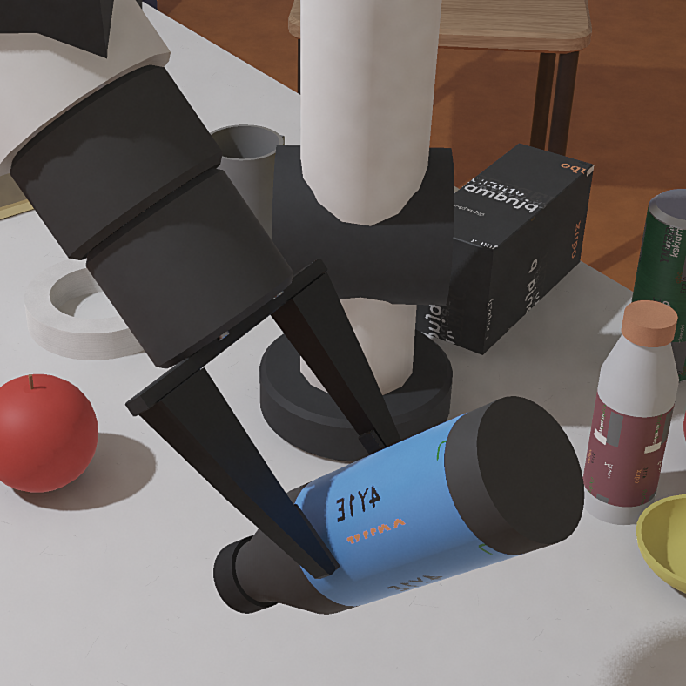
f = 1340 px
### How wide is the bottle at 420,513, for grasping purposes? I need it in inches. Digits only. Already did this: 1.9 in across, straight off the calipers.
1.9

